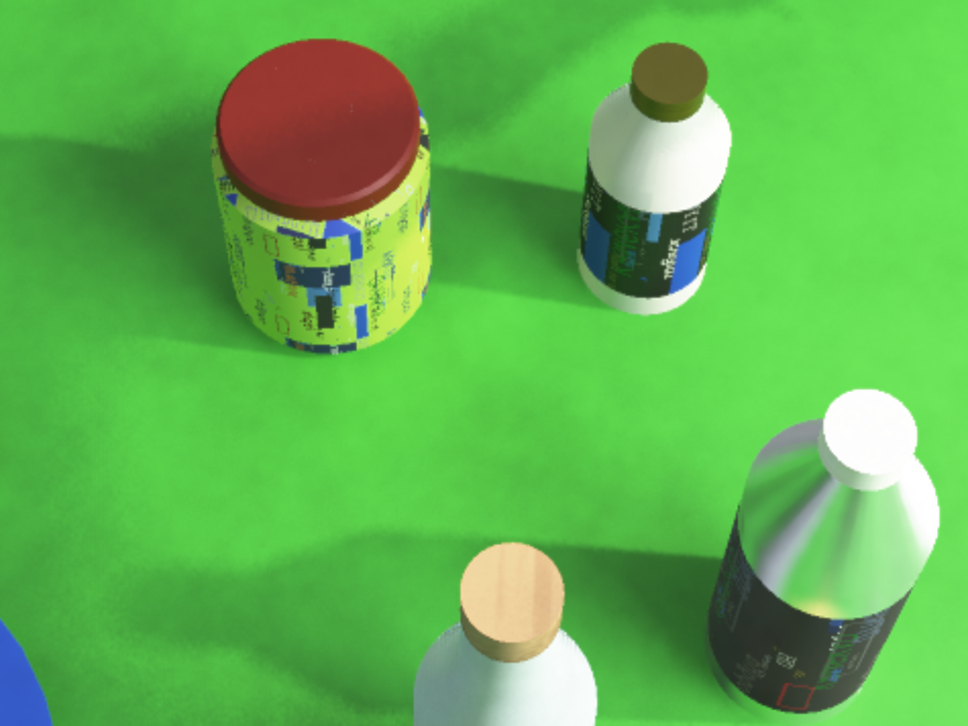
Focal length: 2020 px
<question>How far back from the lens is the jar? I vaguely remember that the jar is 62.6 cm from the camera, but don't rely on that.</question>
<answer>Approx. 78.5 cm.</answer>
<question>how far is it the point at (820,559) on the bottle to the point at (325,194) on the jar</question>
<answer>Approx. 23.7 cm.</answer>
